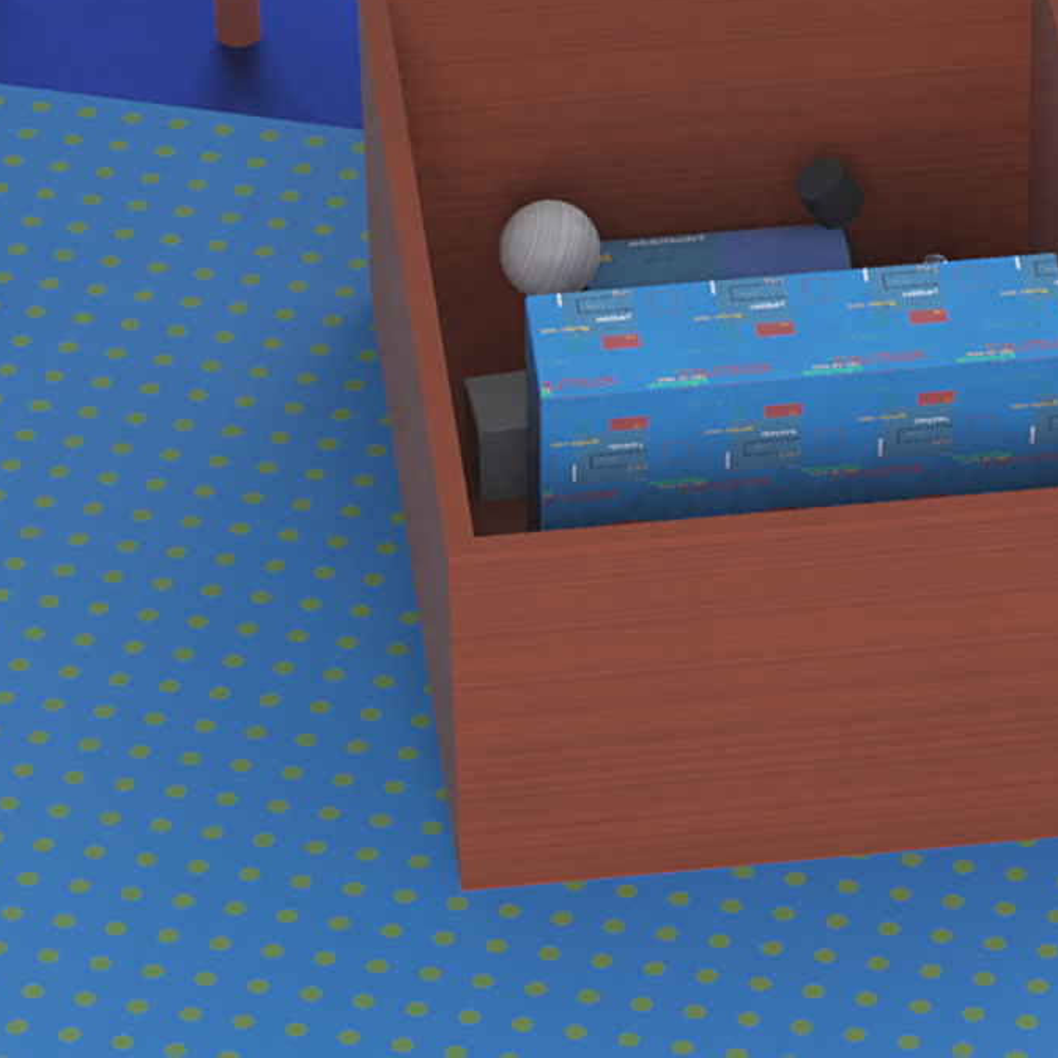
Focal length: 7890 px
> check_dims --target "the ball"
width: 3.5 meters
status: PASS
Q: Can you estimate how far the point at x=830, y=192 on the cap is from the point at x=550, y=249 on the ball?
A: 0.13 meters
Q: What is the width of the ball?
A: That 3.5 meters doesn't fit this picture. I'd estimate 0.04 meters.
